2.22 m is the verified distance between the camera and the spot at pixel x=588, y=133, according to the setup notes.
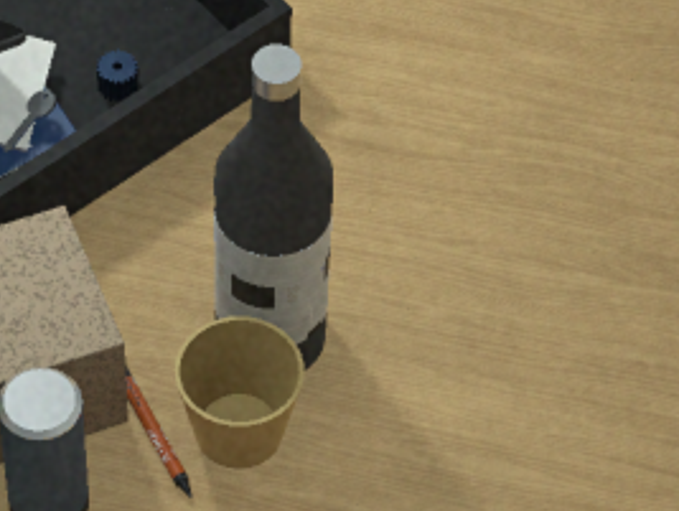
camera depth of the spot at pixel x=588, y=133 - 2.22 m
